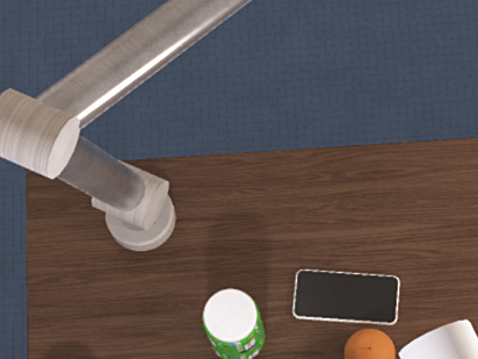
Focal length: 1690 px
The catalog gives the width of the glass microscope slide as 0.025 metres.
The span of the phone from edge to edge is 0.07 metres.
